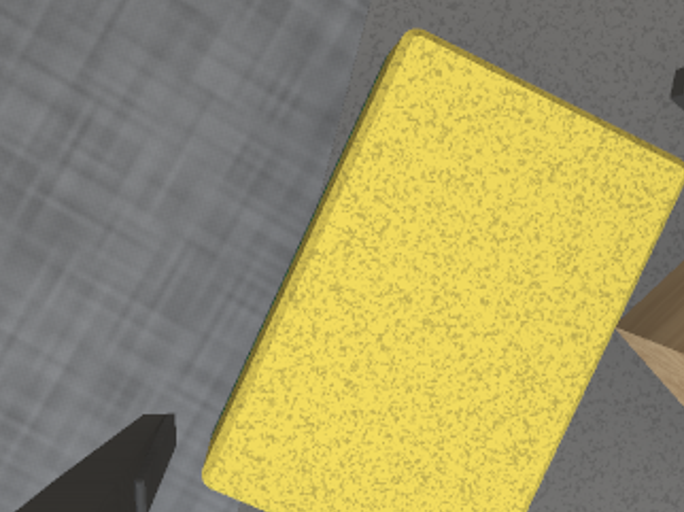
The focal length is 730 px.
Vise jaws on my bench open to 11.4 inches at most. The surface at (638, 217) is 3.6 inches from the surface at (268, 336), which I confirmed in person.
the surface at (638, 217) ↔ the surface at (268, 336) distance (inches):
3.6
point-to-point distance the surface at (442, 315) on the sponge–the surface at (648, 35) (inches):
3.9
